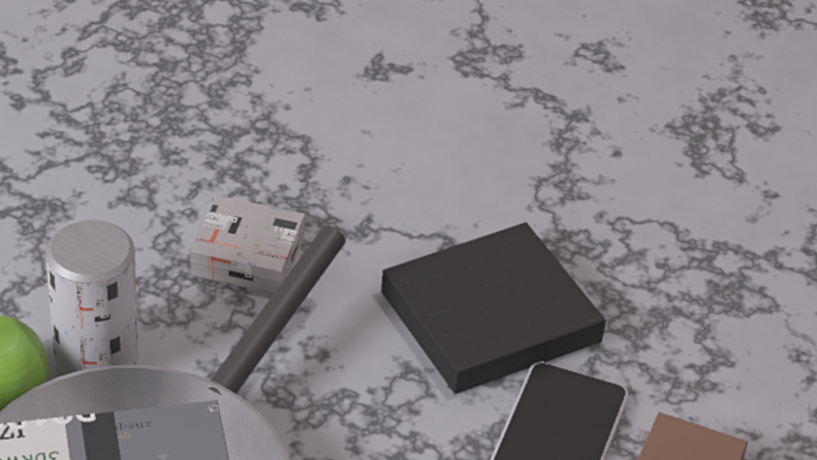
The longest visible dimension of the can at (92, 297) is 0.11 meters.
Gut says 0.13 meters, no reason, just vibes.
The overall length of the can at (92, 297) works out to 0.11 meters.
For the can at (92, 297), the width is 0.06 meters.
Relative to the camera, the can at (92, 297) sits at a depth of 1.58 meters.
